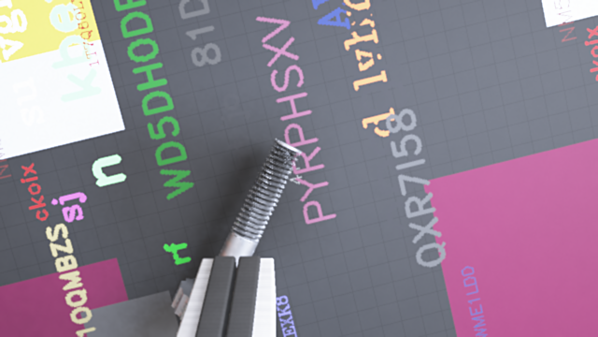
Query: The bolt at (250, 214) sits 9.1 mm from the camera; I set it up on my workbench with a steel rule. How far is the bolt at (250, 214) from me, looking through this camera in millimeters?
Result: It looks closer to 165 mm, so I'd double-check that 9.1 mm.
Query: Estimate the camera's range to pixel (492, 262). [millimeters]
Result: 190 mm
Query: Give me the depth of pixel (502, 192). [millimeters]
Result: 187 mm
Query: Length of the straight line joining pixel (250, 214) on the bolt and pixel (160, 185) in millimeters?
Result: 44 mm
